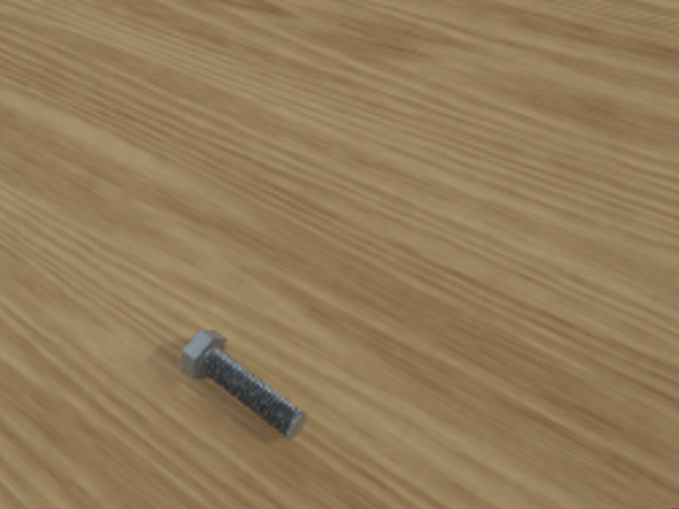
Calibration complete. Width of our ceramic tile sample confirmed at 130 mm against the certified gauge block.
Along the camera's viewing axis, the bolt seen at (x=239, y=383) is 142 mm out.
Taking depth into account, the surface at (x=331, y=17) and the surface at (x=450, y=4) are 32 mm apart.
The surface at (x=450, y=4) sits 202 mm from the camera.
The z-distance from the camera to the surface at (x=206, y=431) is 145 mm.
